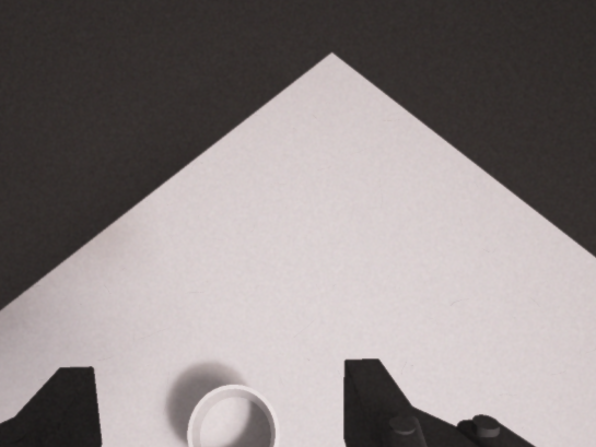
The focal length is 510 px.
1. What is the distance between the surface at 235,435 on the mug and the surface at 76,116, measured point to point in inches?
58.2 inches
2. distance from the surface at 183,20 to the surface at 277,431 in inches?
69.6 inches
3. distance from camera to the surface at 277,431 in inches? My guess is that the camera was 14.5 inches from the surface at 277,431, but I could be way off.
15 inches
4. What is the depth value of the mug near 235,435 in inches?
17.6 inches
